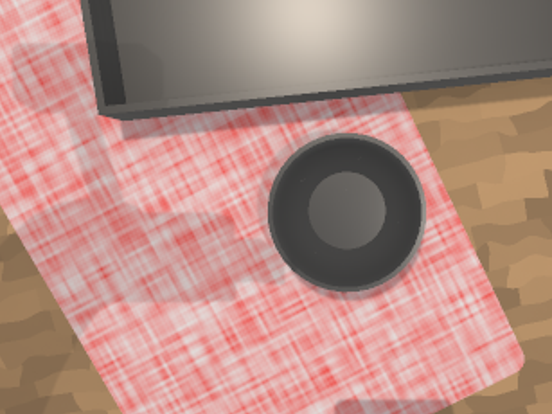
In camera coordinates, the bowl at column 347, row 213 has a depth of 420 millimetres.
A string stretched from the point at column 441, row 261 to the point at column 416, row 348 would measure 62 millimetres.
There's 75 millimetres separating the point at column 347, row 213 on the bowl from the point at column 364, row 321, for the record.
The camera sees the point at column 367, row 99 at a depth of 420 millimetres.
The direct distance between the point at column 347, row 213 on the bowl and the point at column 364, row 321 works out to 75 millimetres.
